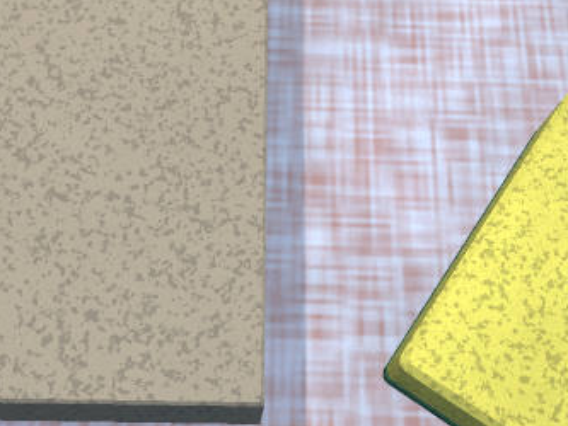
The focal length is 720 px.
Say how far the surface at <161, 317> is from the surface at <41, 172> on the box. The surface at <41, 172> on the box and the surface at <161, 317> are 0.045 m apart.
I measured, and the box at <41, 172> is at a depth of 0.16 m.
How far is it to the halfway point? That would be 0.08 m.
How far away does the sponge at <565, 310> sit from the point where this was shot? Seen from the camera, the sponge at <565, 310> lies at a depth of 0.179 m.
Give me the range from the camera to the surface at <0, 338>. The distance between the lens and the surface at <0, 338> is 0.146 m.
